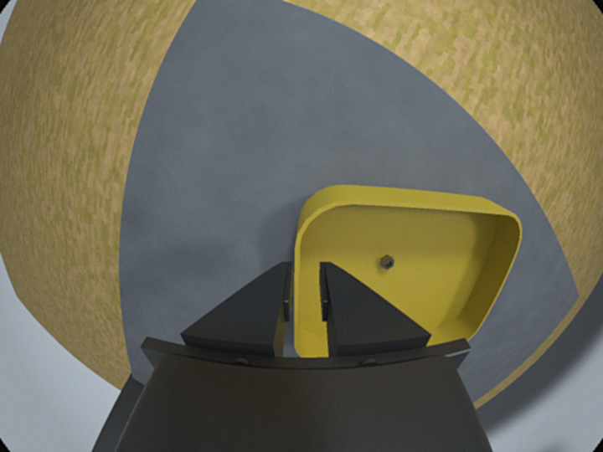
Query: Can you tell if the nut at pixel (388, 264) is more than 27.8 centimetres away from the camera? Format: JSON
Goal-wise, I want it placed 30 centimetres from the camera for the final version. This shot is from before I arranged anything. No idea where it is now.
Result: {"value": false}
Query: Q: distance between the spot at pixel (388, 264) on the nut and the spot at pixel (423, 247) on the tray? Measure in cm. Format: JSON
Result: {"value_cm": 4.3}
